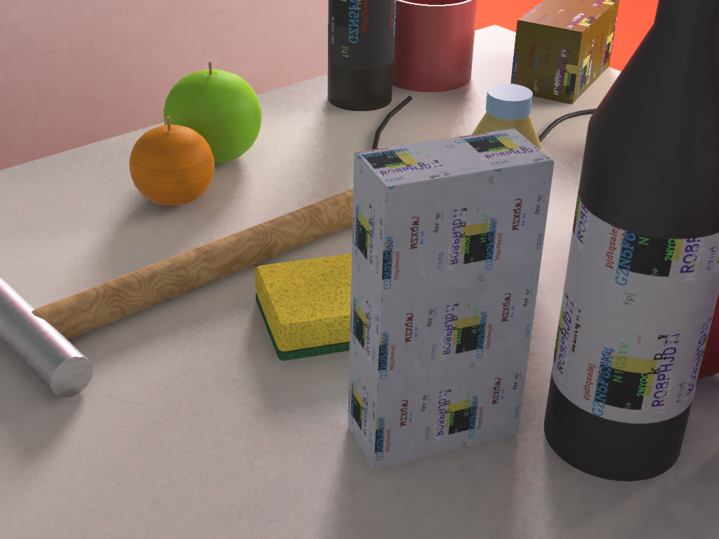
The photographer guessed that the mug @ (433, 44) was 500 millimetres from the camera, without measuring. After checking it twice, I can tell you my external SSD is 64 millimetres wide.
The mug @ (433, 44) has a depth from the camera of 999 millimetres.
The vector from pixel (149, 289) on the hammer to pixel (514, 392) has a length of 246 millimetres.
